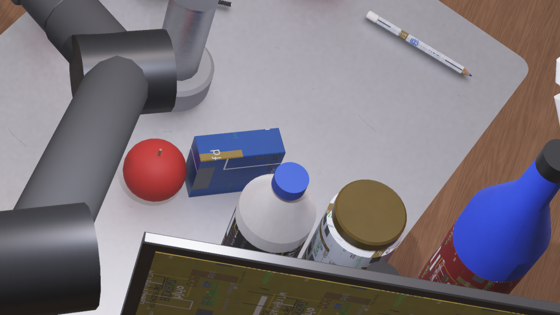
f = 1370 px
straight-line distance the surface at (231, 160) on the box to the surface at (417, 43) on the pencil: 30.3 centimetres
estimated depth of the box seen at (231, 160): 127.9 centimetres
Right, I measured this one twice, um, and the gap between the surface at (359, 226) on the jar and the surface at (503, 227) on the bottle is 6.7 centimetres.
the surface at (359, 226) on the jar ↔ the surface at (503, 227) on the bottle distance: 6.7 centimetres
